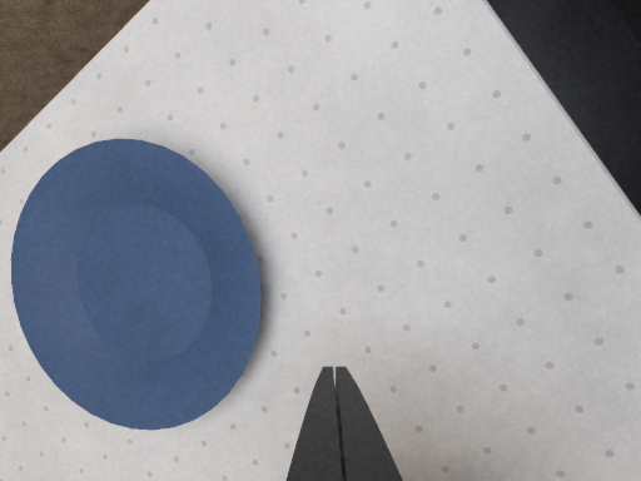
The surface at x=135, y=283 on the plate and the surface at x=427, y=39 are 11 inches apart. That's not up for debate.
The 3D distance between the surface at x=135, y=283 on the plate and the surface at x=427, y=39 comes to 11 inches.
